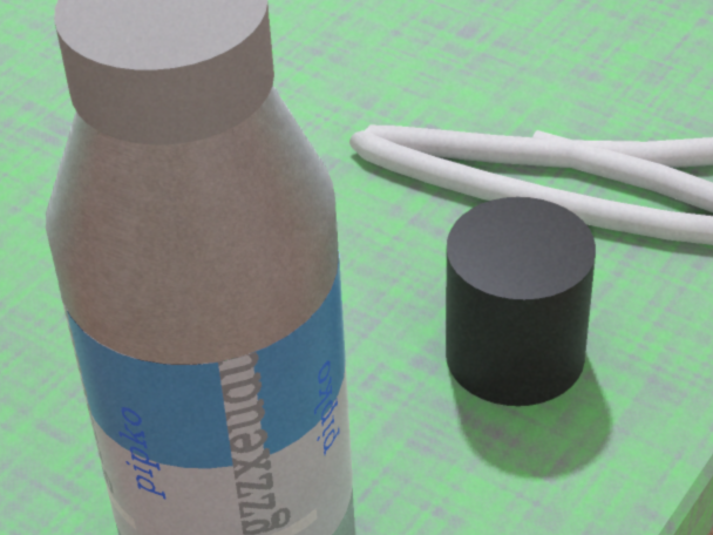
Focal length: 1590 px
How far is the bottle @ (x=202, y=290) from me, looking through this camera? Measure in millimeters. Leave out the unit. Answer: 234
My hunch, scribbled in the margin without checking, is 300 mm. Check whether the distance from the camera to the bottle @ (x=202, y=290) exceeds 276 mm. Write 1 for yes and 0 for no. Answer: 0
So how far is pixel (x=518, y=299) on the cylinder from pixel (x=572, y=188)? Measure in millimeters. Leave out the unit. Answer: 78
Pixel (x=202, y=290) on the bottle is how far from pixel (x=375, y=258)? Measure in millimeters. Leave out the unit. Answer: 134
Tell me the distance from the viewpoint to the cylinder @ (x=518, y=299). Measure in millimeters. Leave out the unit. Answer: 309
